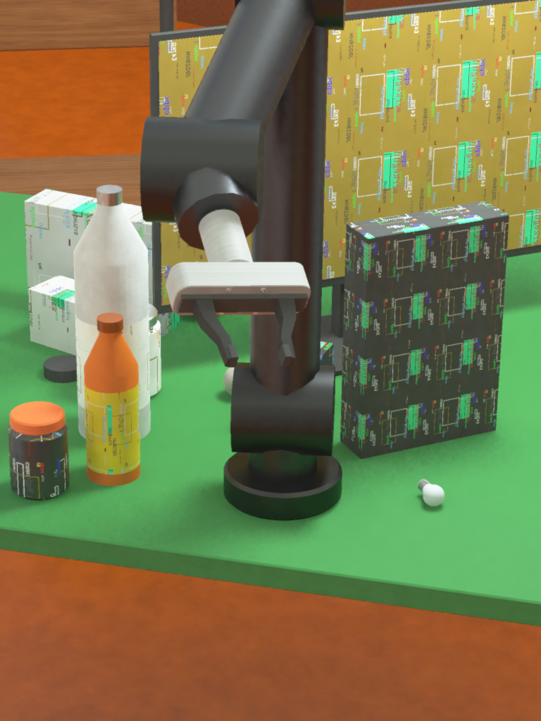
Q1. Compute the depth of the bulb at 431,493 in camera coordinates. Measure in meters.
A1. 2.35

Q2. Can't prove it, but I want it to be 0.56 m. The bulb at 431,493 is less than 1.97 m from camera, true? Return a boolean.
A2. False

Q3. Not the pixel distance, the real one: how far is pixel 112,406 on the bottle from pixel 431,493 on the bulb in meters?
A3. 0.38

